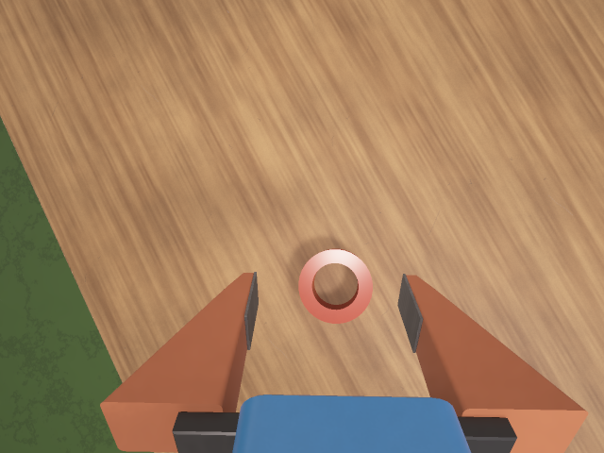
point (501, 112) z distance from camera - 10 inches
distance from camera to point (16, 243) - 42 inches
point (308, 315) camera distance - 10 inches
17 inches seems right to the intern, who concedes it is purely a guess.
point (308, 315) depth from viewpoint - 10 inches
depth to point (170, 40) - 11 inches
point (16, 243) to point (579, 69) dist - 53 inches
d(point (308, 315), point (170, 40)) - 10 inches
